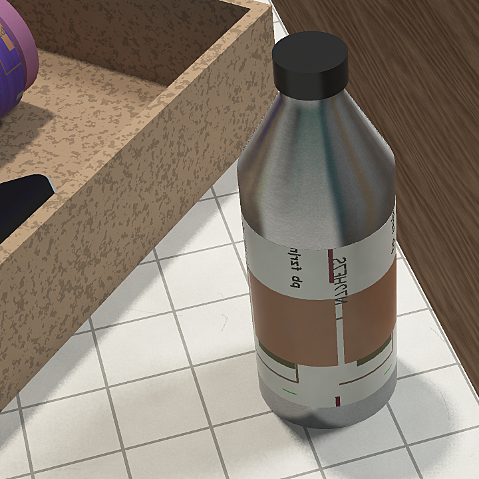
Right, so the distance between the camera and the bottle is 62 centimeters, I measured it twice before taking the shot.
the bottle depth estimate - 62 centimeters
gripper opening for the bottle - 7 centimeters
